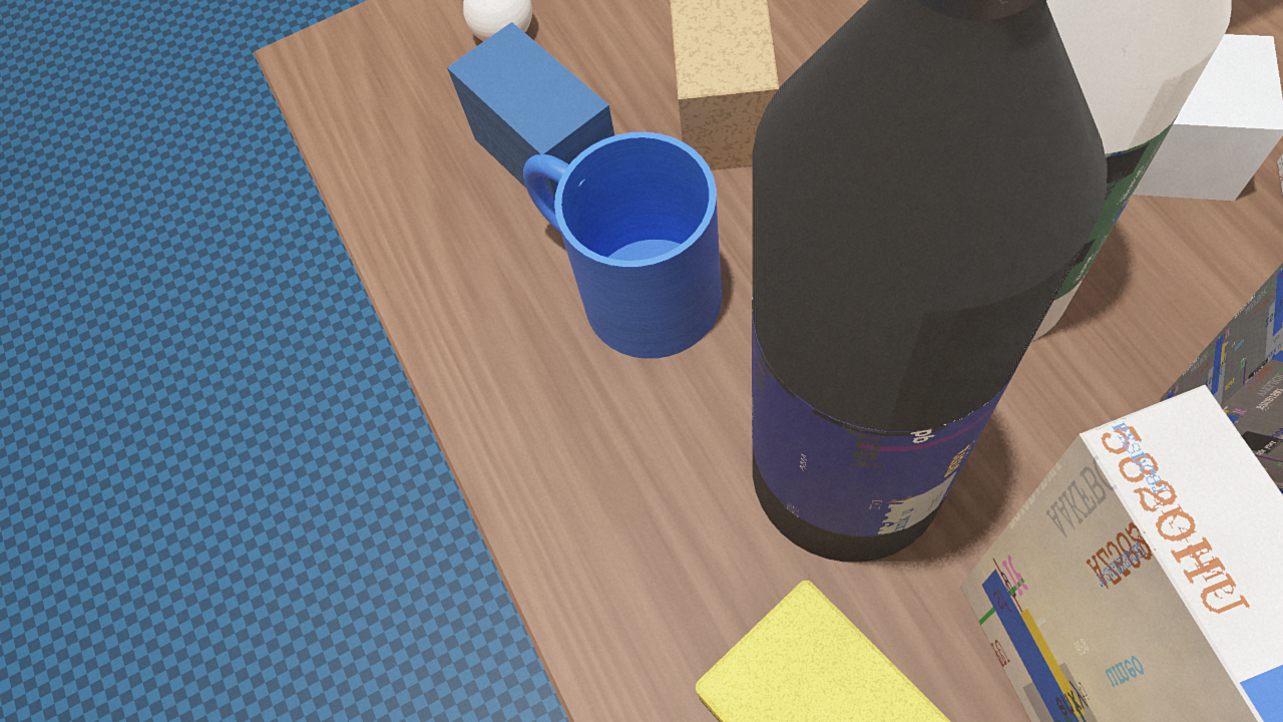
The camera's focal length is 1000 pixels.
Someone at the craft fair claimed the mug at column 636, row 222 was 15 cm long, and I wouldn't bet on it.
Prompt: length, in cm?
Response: 10.8

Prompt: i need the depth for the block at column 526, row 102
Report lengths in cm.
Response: 50.3

